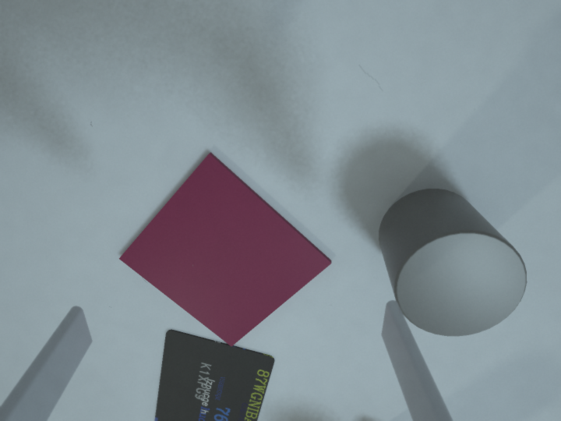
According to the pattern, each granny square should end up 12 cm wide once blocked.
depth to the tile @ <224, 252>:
15.4 cm.
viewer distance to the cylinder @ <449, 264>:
10.6 cm.
